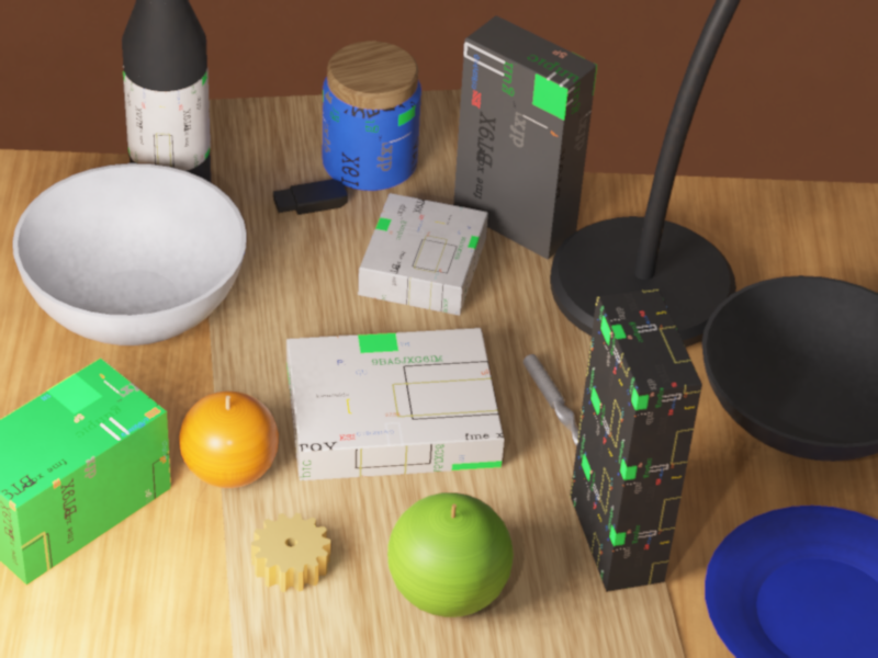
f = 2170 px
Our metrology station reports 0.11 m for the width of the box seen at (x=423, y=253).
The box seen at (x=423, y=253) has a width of 0.11 m.
